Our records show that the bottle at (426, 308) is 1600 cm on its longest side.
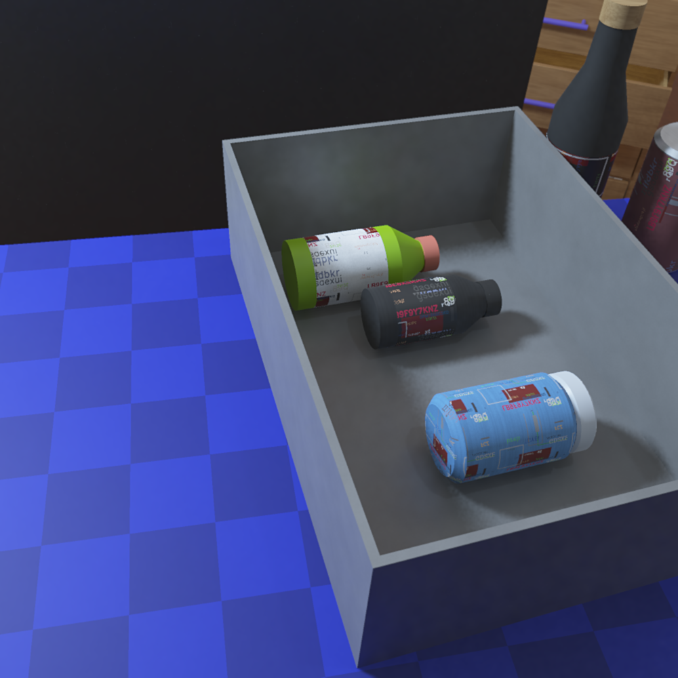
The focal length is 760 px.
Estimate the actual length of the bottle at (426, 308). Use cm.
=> Roughly 11.4 cm. The 1600 cm figure must have the wrong number or unit.
